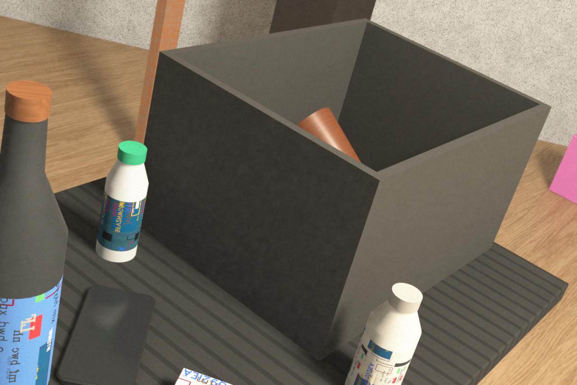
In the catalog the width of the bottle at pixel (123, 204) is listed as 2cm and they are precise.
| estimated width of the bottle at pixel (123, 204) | 2cm |
